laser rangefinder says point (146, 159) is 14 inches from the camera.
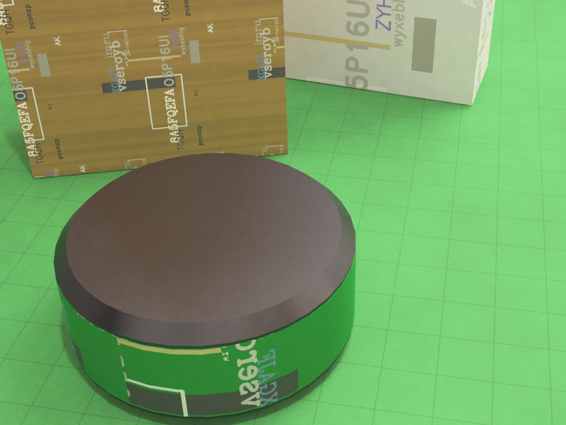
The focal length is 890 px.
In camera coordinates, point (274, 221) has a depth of 10 inches.
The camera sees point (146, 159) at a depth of 14 inches.
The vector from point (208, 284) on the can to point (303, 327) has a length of 1 inch.
